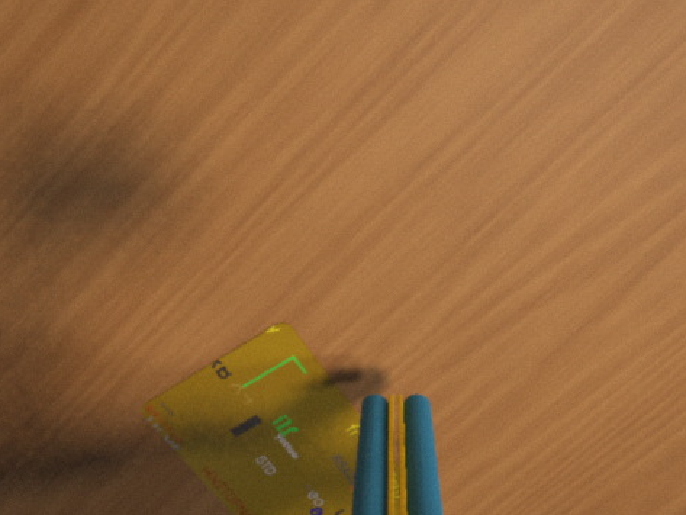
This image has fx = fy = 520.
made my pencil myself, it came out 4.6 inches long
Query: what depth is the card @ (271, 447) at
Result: 6.6 inches.
